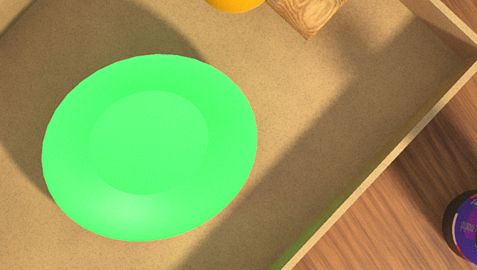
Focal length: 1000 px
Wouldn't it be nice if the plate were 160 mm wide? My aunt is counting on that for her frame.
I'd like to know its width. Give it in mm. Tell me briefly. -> Roughly 167 mm.
